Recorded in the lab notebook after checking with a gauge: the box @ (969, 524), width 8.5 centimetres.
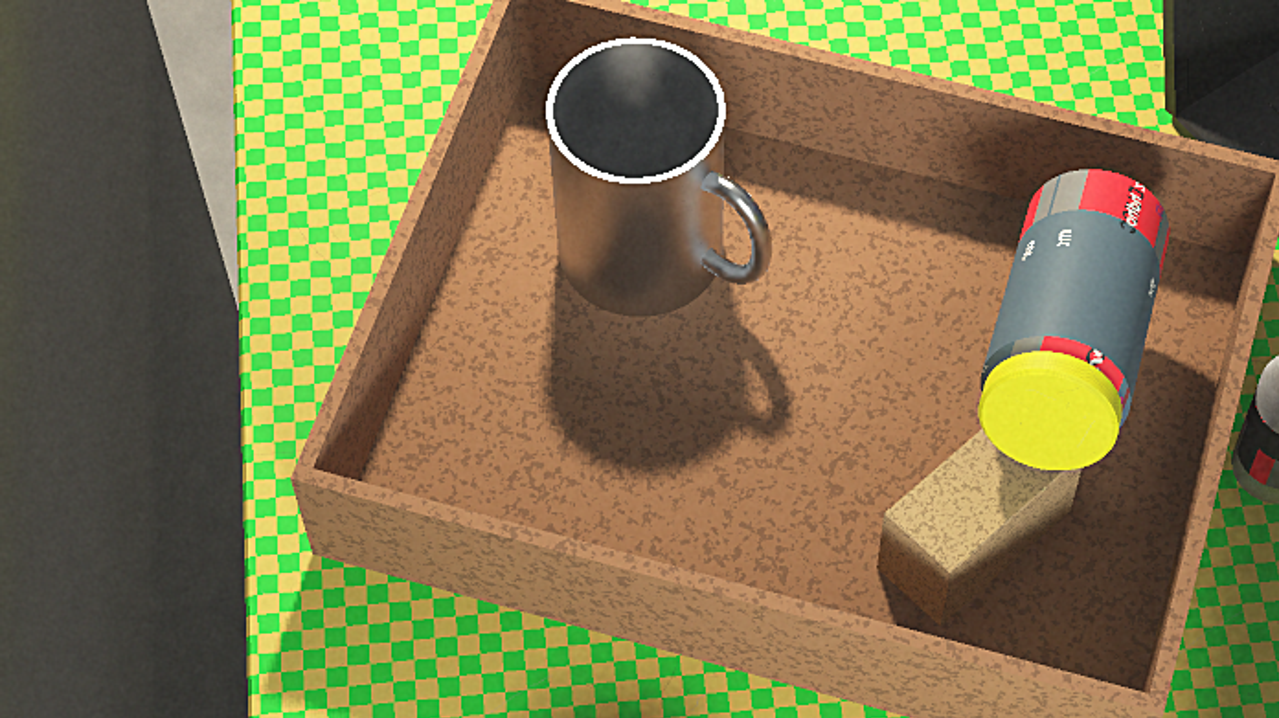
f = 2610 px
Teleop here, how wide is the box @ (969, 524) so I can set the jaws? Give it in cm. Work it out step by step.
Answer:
Real span ≈ 8.5 cm (from the question)
There's nothing to calculate: the width is 8.5 cm.
